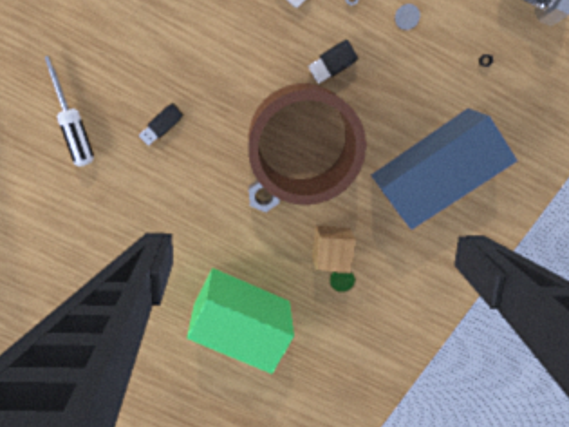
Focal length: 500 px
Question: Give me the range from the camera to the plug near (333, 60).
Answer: 40.4 centimetres

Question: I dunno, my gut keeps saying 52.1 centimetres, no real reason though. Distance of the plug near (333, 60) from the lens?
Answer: 40.4 centimetres

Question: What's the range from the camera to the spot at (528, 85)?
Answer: 43.7 centimetres

